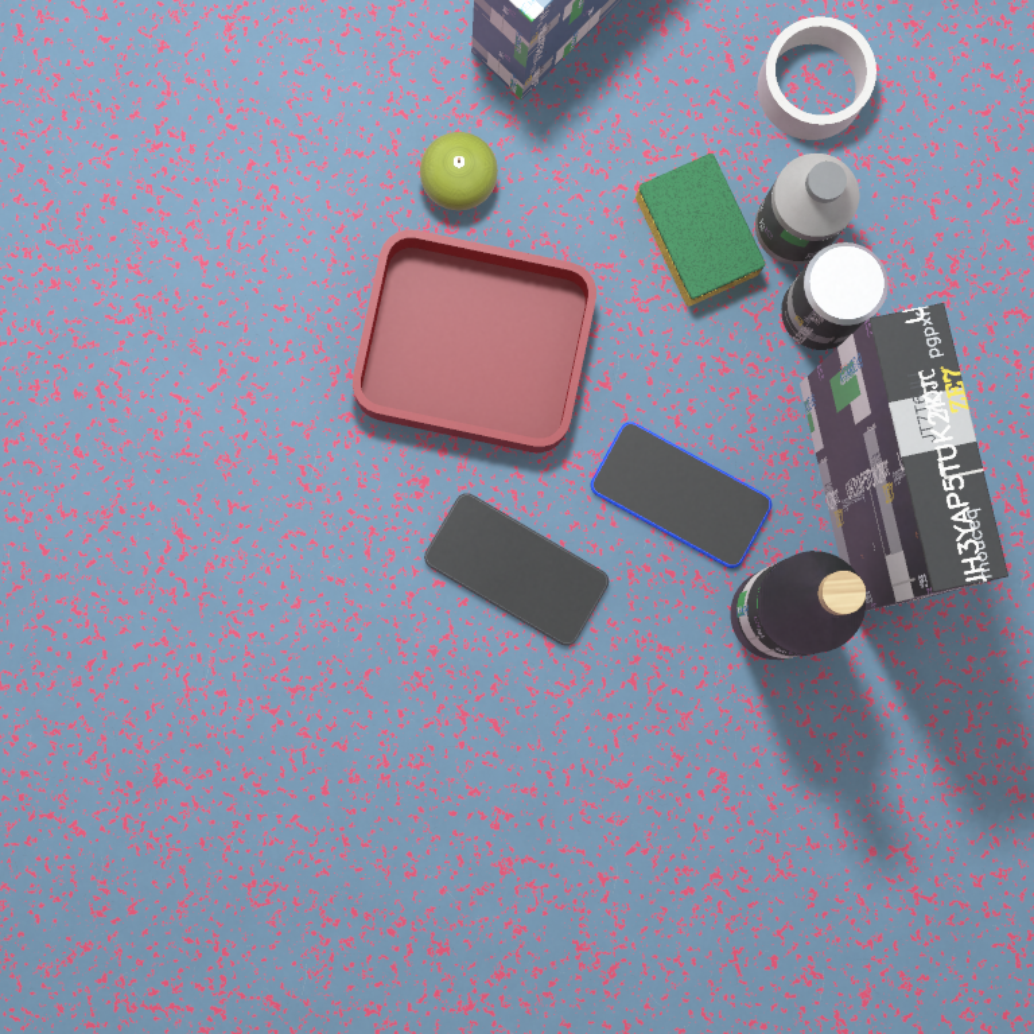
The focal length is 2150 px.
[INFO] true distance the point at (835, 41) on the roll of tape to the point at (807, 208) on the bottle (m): 0.2
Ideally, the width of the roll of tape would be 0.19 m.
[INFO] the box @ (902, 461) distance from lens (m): 1.5
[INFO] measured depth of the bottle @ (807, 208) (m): 1.69
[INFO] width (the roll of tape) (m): 0.09
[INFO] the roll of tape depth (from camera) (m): 1.81
